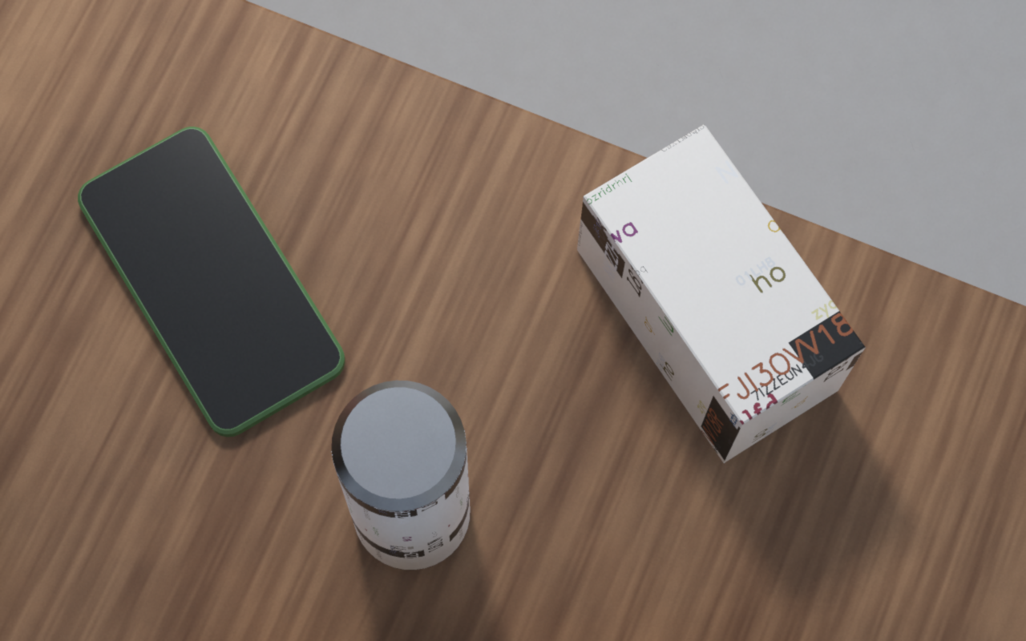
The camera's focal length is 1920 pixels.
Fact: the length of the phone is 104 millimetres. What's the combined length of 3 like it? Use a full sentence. It works out to 312 millimetres.
